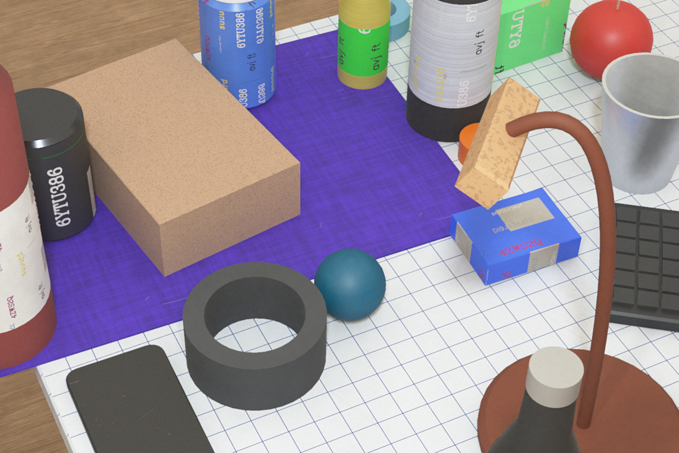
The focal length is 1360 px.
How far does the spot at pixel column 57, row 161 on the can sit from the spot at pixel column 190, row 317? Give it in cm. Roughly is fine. About 17 cm.
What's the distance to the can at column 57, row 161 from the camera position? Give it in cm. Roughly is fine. Close to 107 cm.
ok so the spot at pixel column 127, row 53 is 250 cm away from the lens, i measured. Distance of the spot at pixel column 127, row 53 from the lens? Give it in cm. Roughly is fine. Using the given value, 250 cm.
